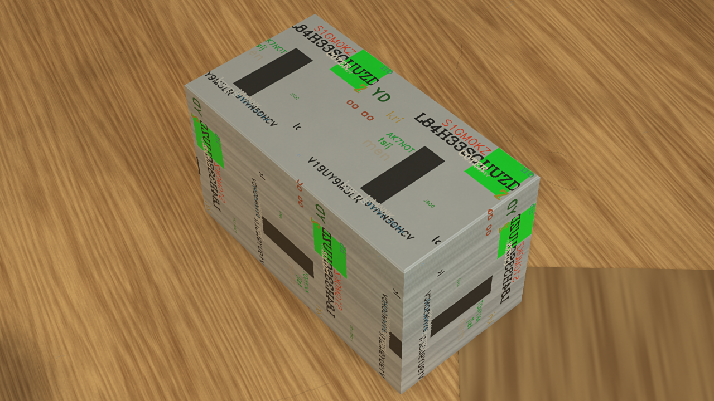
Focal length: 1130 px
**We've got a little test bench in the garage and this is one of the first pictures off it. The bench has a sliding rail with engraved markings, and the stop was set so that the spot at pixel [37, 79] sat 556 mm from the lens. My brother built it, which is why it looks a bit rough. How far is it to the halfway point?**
278 mm

